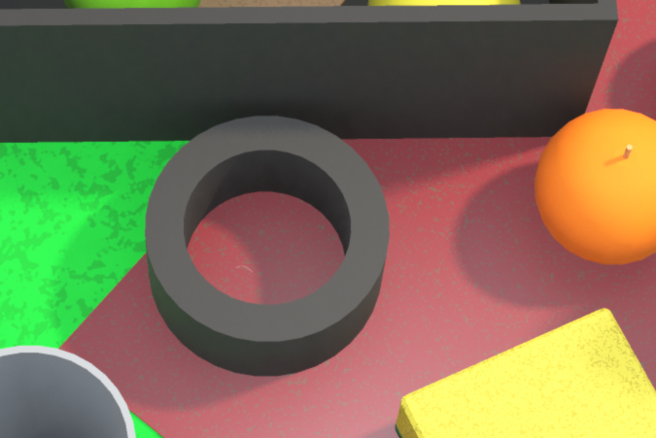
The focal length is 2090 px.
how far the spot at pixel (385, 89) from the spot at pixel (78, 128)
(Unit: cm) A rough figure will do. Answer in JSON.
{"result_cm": 15}
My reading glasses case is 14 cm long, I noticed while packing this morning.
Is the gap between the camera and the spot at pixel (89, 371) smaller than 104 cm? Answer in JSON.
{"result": true}
